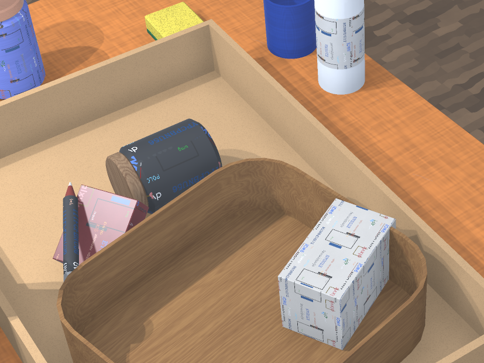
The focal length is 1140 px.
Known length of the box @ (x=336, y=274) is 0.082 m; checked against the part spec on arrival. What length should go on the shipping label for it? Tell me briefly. 0.082 m.
